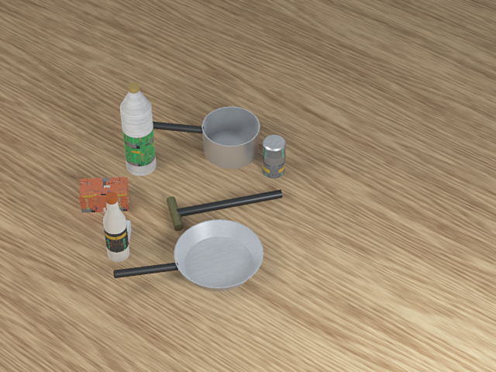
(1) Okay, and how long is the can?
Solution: ~0.13 m
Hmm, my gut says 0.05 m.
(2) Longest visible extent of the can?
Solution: ~0.13 m
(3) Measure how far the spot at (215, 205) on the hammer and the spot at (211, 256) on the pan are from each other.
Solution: ~0.17 m
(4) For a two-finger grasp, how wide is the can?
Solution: ~0.06 m
